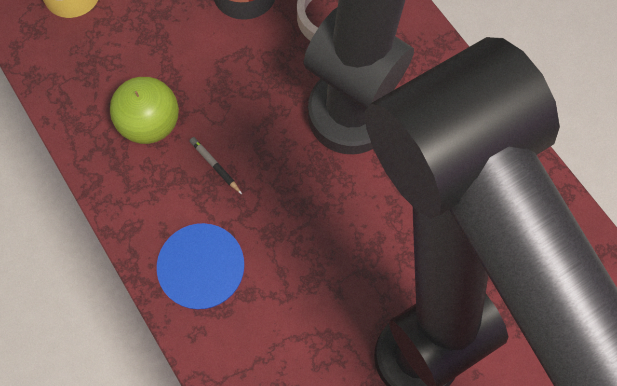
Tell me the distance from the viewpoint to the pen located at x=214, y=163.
Depth: 88.5 centimetres.

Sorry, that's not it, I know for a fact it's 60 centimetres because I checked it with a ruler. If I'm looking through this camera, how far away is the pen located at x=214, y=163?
It's 60 centimetres.

